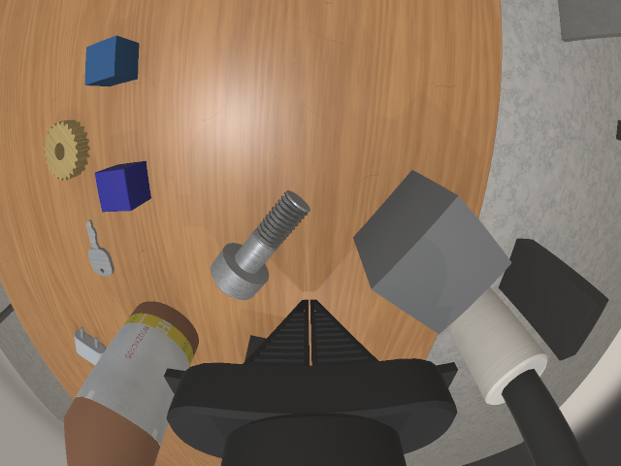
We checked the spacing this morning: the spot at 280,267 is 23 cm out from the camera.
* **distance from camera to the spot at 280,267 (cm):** 23
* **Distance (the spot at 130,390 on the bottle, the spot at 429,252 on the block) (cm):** 23.5
